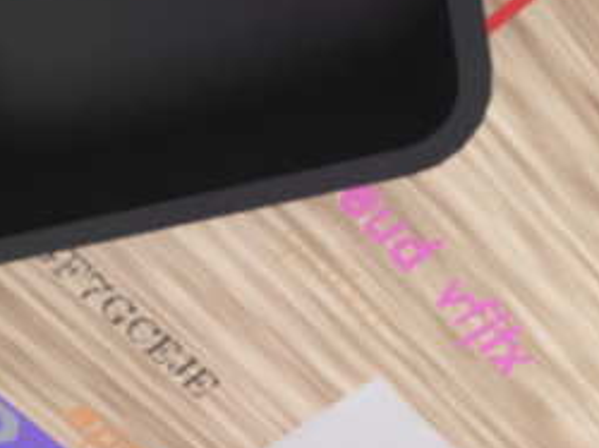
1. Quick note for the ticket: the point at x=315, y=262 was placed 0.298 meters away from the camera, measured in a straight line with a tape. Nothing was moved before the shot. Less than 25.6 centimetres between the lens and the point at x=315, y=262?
no
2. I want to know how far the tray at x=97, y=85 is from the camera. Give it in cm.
26.8 centimetres
